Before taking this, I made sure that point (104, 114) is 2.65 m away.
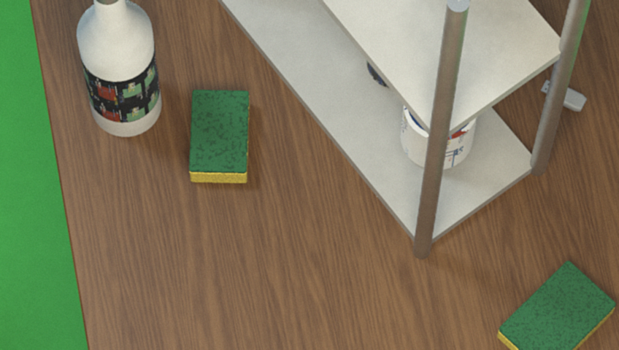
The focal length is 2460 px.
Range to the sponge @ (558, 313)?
It's 2.6 m away.
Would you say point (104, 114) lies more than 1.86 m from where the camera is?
yes
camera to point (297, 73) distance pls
2.71 m from the camera.
